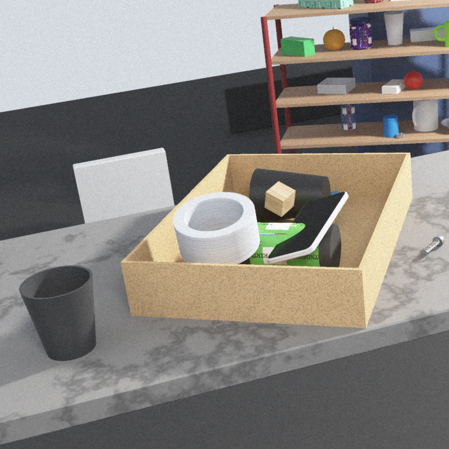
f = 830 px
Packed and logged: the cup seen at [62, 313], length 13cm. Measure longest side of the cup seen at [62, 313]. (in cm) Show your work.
Actual size = 13.0 cm (your figure)
So the length is 13.0 cm.
